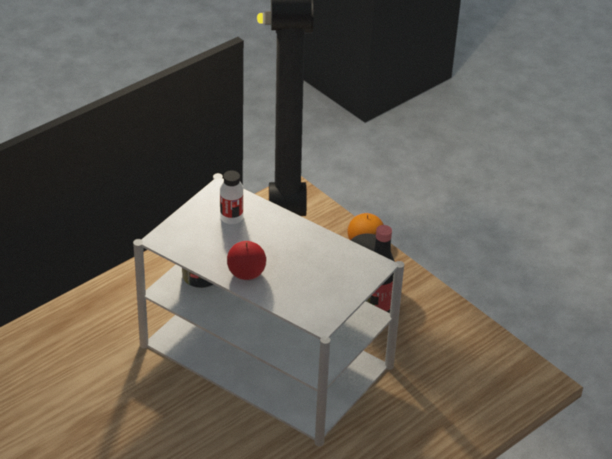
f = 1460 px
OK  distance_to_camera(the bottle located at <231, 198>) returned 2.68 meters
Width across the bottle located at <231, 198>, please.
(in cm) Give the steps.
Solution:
Depth ≈ 268.0 cm (your figure)
Edge pixels: (220, 197), (243, 197)
Size in the image = 243 - 220 = 23 px
True size = depth * size in the image / focal length = 268.0 * 23 / 1460 = 4.2 cm
